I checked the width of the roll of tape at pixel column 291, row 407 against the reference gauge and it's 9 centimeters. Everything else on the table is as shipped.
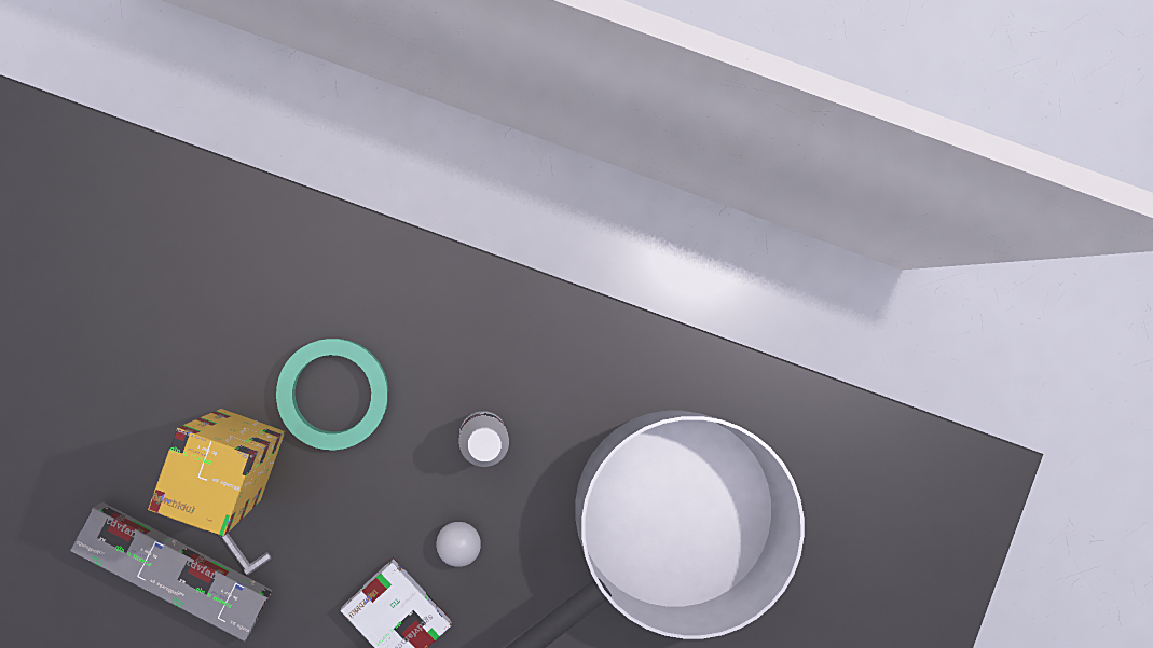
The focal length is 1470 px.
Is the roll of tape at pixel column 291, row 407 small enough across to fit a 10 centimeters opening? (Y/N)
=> Y
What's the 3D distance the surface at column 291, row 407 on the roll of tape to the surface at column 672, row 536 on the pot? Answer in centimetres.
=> 33
